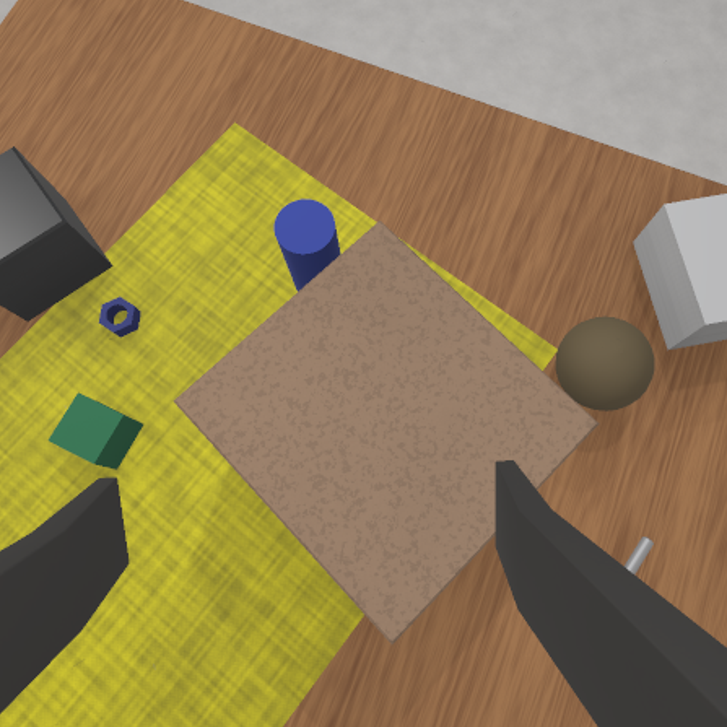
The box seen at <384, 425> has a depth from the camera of 0.202 m.
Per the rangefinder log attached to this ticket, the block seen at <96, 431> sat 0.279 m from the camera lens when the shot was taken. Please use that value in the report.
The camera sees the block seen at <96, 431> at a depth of 0.279 m.
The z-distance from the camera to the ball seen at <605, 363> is 0.258 m.
